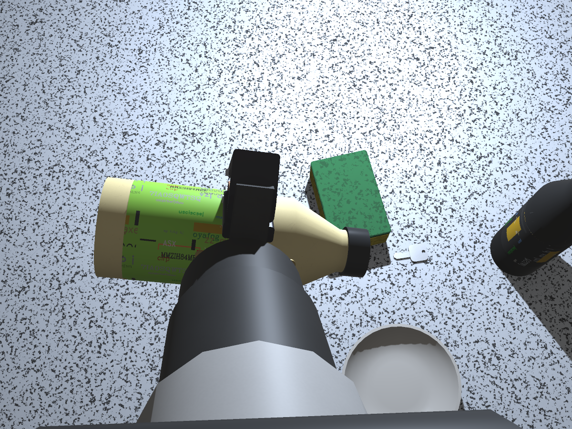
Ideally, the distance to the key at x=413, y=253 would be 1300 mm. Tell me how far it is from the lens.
738 mm
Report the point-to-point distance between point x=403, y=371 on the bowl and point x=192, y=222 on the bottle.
415 mm
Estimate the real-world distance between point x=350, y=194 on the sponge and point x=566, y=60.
353 mm
